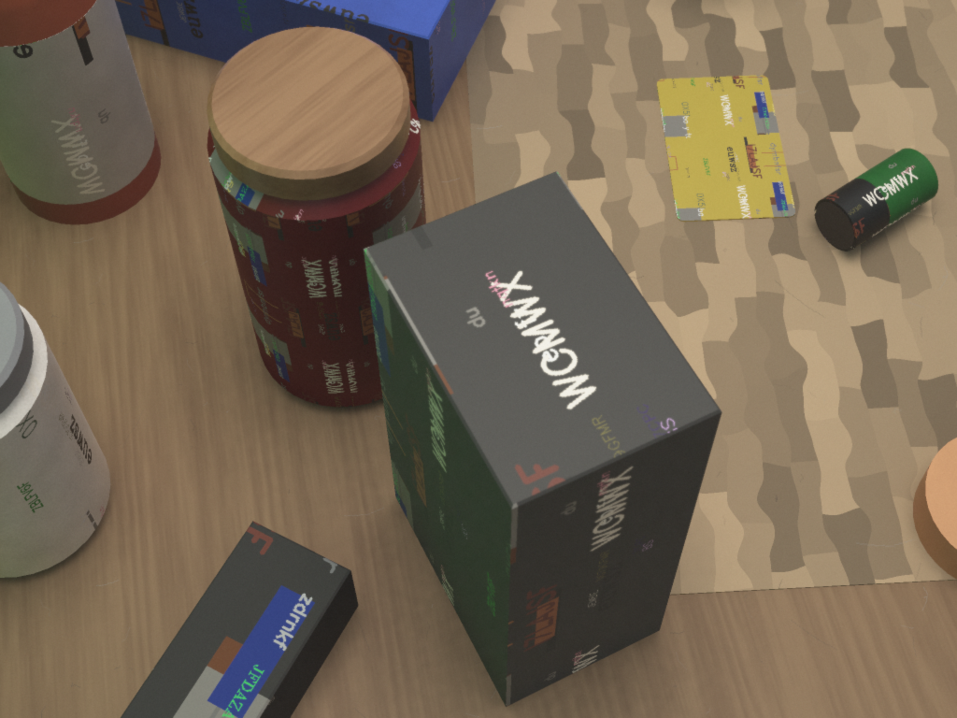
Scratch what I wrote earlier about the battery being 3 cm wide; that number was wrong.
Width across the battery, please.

I'd estimate 2.5 cm.

